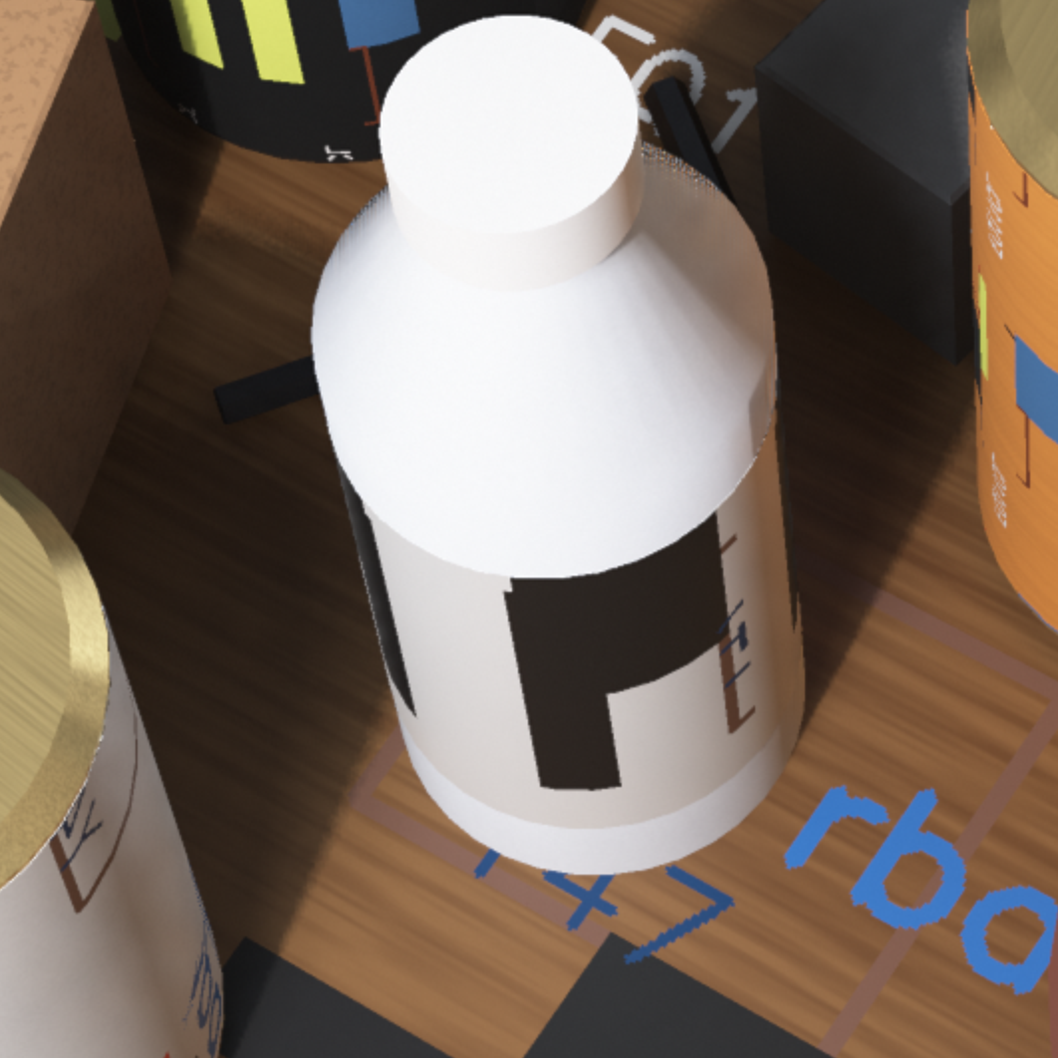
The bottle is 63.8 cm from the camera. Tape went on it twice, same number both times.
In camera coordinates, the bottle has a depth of 63.8 cm.
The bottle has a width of 5.5 cm.
